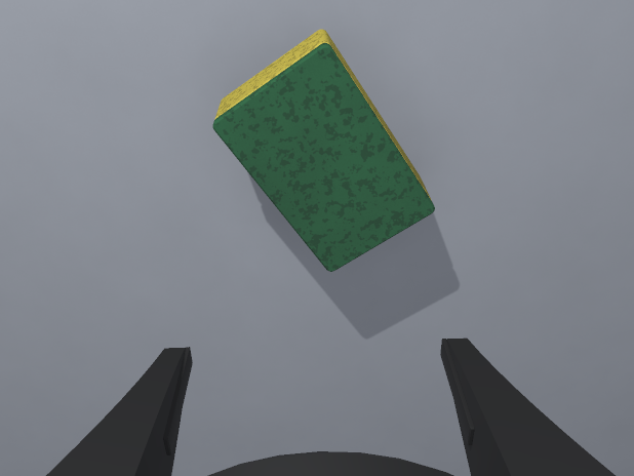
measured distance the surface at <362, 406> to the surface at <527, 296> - 14.1 centimeters
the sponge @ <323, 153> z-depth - 29.3 centimeters
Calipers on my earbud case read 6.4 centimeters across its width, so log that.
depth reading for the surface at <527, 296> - 39.1 centimeters
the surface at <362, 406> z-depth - 43.3 centimeters
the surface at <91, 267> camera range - 36.6 centimeters
